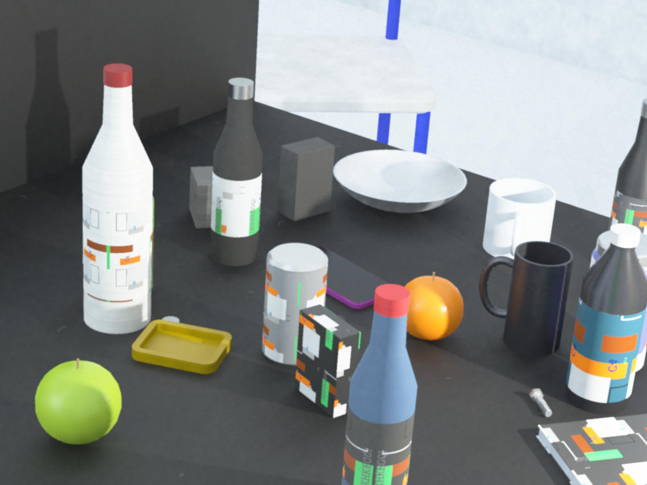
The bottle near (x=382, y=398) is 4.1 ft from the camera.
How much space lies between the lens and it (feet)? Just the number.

4.1

